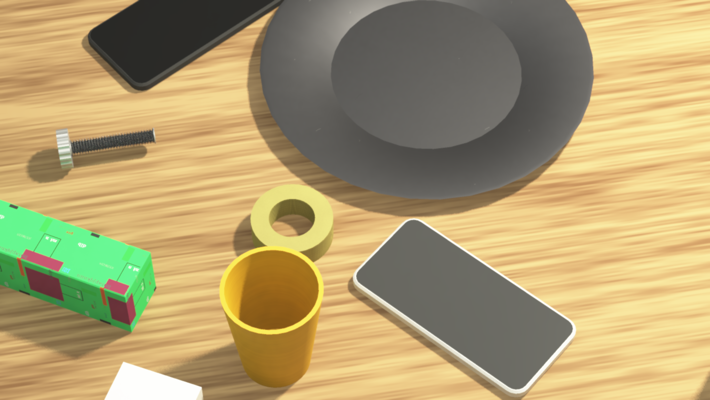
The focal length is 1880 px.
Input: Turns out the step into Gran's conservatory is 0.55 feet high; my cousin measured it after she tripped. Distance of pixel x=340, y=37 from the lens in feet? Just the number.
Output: 4.6
